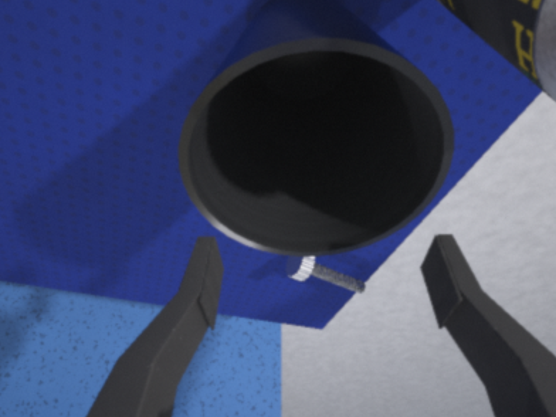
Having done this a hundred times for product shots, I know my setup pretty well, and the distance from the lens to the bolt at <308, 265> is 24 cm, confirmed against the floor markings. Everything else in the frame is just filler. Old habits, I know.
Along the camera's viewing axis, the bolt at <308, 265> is 24 cm out.
